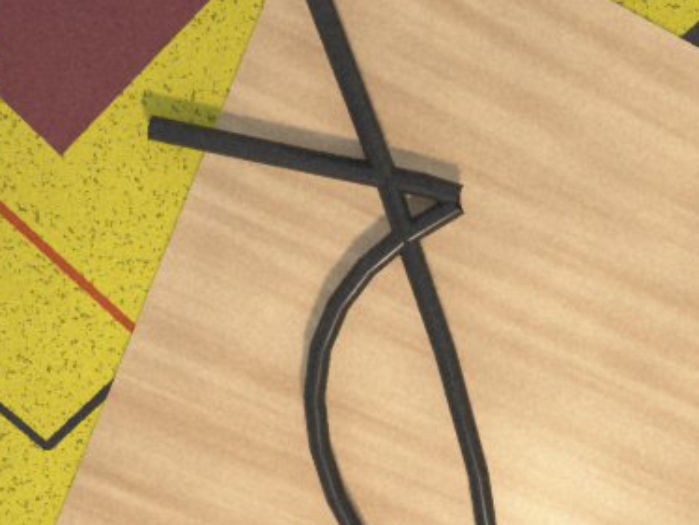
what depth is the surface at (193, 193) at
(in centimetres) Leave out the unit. 21.5
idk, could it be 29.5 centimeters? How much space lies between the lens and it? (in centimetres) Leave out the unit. 21.5
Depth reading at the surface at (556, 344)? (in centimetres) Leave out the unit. 21.8
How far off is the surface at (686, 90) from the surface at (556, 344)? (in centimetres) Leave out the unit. 7.6
